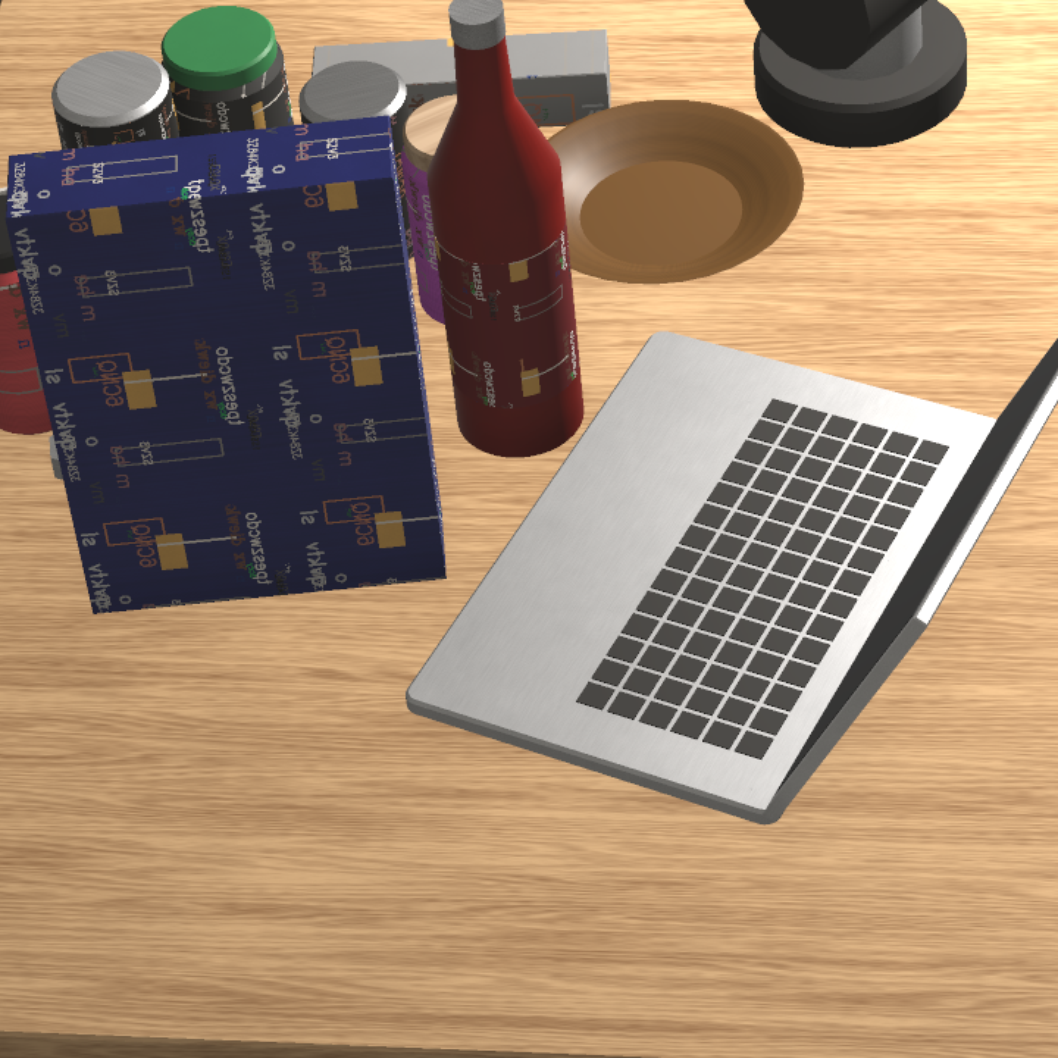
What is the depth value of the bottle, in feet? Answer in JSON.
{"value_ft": 7.3}
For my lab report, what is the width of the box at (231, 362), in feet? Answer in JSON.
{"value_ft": 0.7}
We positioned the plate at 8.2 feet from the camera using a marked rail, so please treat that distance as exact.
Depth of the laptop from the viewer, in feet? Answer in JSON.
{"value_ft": 7.3}
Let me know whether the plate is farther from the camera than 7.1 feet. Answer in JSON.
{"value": true}
